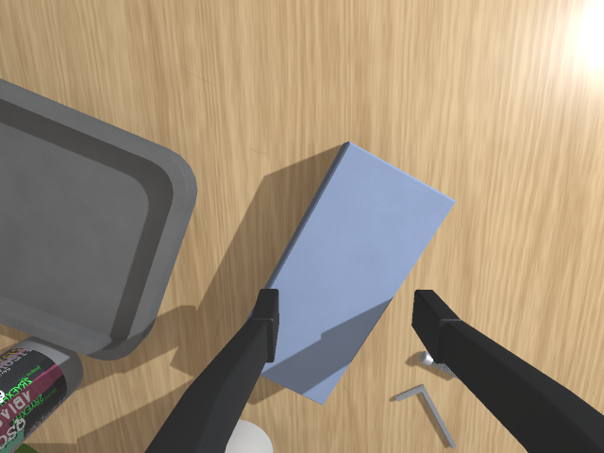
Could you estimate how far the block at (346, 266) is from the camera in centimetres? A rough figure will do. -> Roughly 16cm.
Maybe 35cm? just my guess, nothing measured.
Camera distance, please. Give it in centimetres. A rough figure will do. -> Roughly 16cm.
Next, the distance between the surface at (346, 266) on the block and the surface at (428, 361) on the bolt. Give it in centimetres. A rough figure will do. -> Close to 9cm.
